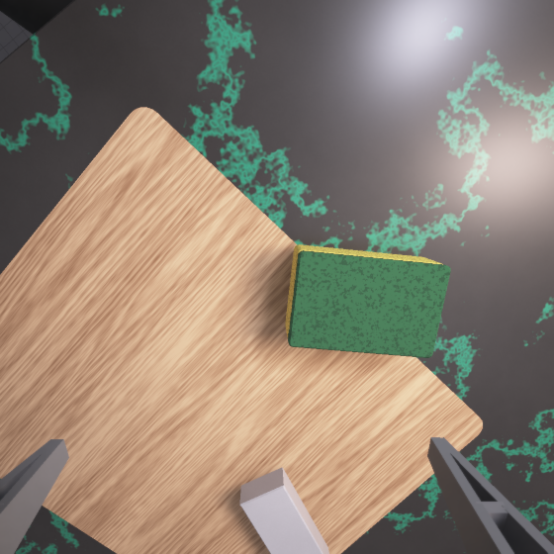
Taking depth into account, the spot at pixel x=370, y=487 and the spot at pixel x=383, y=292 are 17 cm apart.
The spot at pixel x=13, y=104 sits 20 cm from the camera.
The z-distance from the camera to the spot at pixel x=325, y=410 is 25 cm.
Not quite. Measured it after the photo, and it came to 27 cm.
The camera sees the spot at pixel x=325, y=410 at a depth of 27 cm.
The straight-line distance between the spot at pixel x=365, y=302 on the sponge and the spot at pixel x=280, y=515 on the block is 18 cm.
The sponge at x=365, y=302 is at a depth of 21 cm.
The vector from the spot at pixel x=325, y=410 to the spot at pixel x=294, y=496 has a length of 7 cm.
